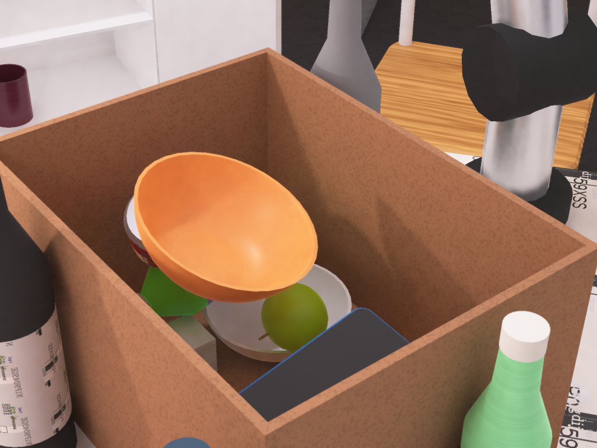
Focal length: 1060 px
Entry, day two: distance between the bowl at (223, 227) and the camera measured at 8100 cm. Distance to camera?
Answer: I think there's been a mix-up: it looks like 89.9 cm, not 8100 cm.
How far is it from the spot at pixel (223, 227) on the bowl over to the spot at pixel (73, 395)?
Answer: 18.9 cm
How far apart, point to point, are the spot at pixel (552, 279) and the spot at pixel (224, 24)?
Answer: 125.6 cm
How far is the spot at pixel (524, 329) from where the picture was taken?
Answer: 66.7 cm
